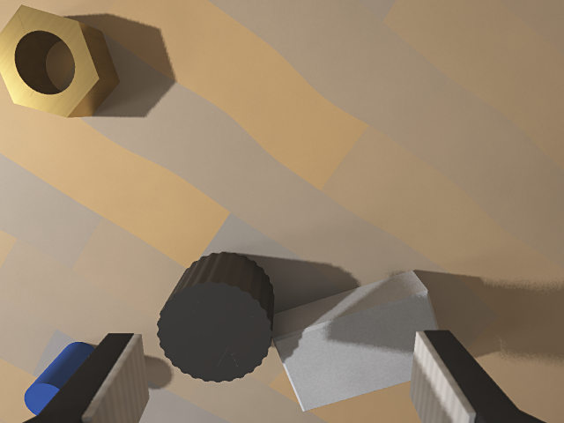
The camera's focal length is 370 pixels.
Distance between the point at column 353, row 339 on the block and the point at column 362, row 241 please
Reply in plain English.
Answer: The distance from the point at column 353, row 339 on the block to the point at column 362, row 241 is 41 mm.
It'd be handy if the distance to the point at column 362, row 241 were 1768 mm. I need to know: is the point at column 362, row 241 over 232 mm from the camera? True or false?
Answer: False.
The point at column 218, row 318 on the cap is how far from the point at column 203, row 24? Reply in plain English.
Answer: Taking depth into account, the point at column 218, row 318 on the cap and the point at column 203, row 24 are 110 mm apart.
